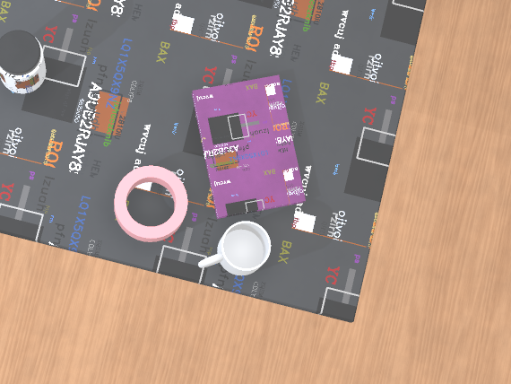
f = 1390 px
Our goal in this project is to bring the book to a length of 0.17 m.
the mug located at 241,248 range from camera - 2.15 m
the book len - 0.2 m
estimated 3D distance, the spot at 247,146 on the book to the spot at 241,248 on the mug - 0.16 m
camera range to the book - 2.17 m
